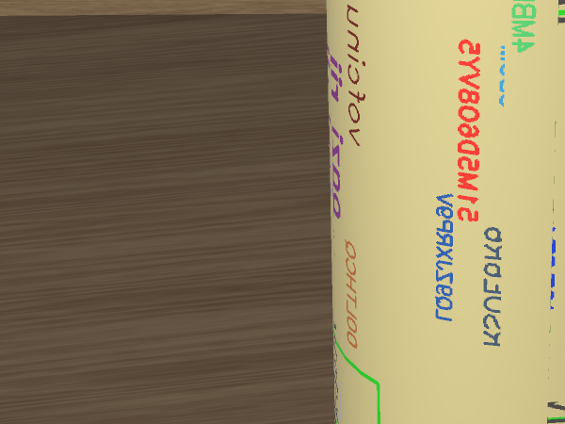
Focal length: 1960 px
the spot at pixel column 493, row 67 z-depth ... 9 in
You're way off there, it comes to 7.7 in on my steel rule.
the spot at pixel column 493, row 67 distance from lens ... 7.7 in
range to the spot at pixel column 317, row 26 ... 94.7 in
